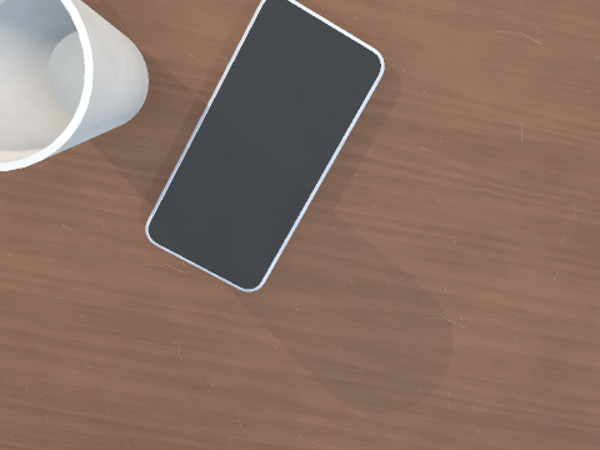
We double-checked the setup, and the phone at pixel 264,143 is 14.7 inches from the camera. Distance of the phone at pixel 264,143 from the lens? 14.7 inches
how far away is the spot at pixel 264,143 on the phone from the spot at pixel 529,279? 8.4 inches
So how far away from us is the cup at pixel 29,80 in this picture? 14 inches
